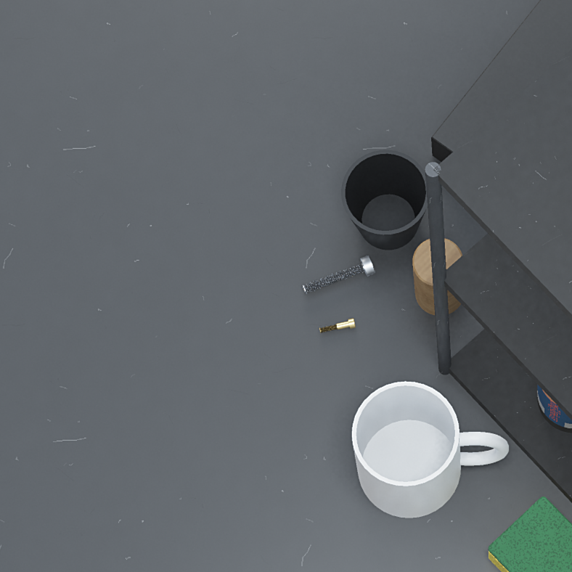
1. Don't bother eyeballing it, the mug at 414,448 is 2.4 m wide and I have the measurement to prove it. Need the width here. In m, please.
It looks closer to 0.09 m, so I'd double-check that 2.4 m.
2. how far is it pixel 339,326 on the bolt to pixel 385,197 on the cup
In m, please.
About 0.11 m.
